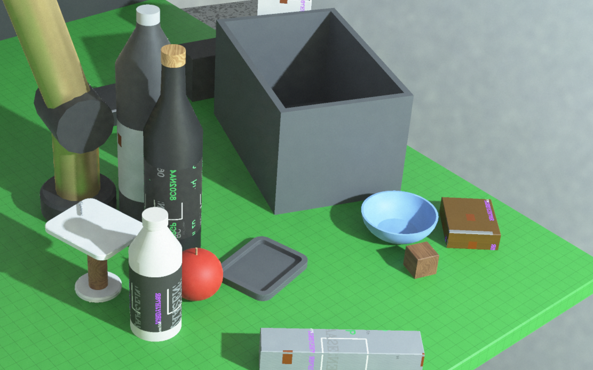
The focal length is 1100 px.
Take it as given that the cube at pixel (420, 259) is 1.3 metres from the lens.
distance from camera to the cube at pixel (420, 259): 1.3 metres.
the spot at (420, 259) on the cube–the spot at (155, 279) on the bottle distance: 0.33 metres.
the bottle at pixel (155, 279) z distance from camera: 1.15 metres.
